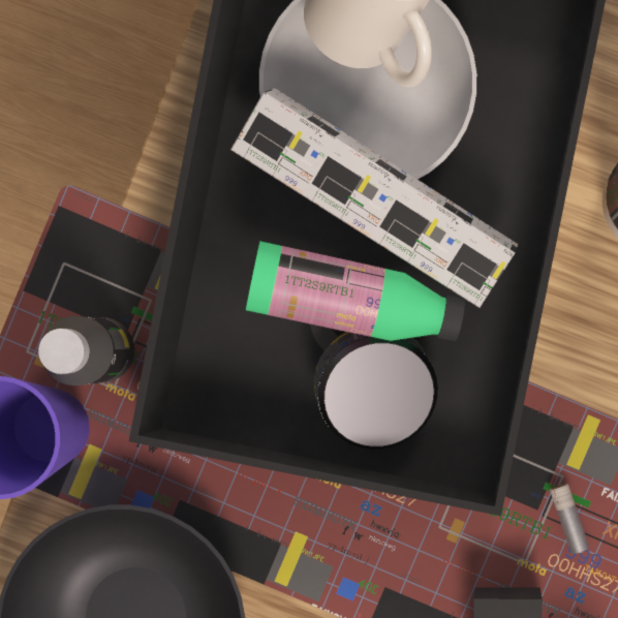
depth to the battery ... 107 centimetres
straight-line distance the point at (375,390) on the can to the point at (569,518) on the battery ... 17 centimetres
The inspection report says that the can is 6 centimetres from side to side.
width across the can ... 6 centimetres
